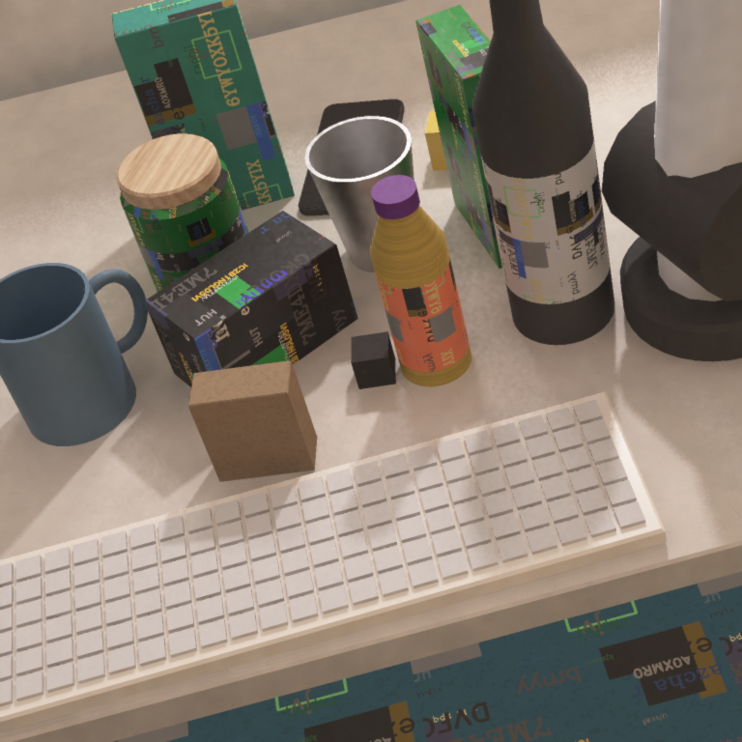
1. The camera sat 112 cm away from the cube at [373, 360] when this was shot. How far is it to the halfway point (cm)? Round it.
56 cm
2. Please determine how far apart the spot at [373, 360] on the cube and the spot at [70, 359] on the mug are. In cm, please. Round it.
22 cm
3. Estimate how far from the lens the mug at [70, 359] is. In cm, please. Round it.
109 cm
